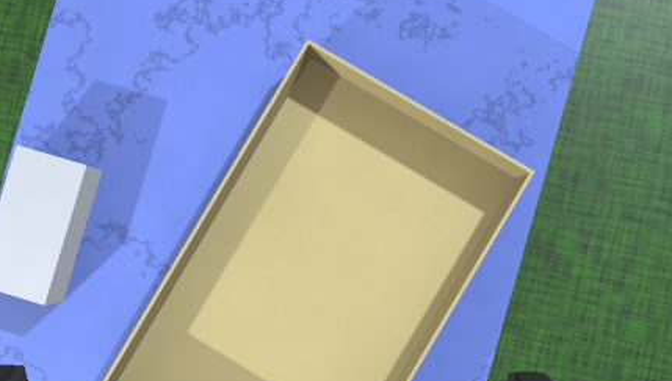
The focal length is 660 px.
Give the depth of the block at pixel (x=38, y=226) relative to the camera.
around 396 millimeters

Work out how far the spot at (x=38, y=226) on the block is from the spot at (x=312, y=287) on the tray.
around 173 millimeters

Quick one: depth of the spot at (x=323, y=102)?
around 428 millimeters

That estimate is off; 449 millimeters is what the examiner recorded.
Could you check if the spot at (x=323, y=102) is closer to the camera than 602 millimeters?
yes

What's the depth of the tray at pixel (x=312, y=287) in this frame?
around 438 millimeters

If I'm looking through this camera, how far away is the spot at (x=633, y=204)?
around 448 millimeters

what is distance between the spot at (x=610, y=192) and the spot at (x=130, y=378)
around 345 millimeters

